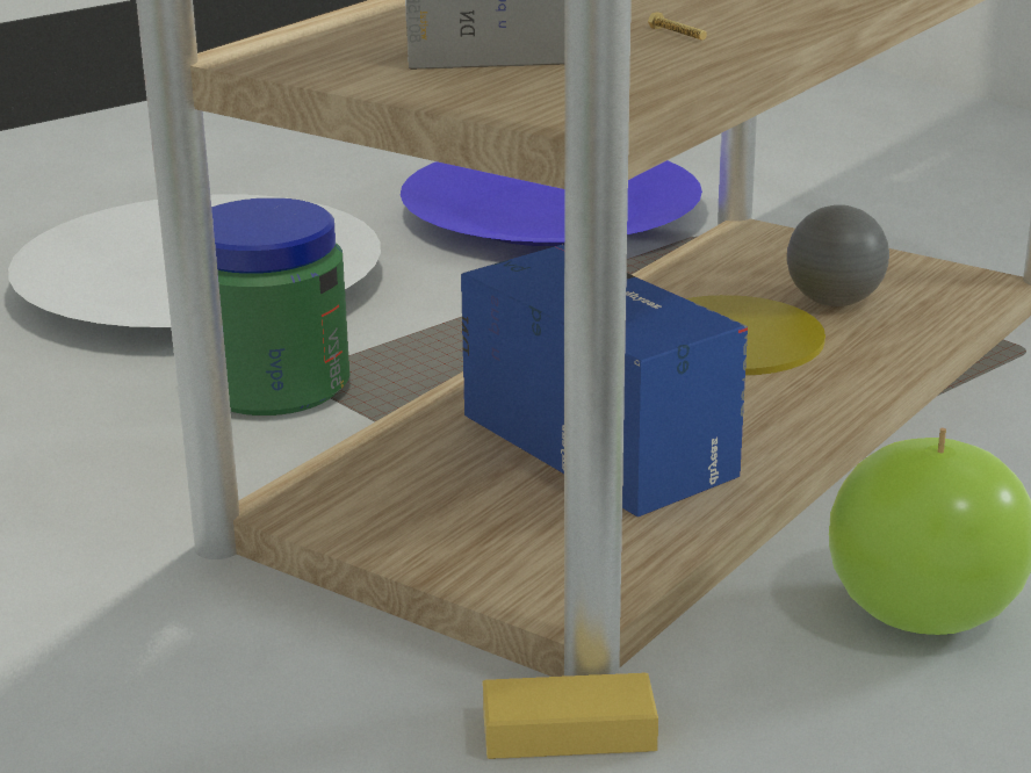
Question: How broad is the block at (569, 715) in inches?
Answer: 1.2

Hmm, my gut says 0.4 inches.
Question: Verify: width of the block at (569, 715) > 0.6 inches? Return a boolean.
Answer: True

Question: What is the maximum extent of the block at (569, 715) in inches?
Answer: 2.5

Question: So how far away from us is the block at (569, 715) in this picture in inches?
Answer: 26.8

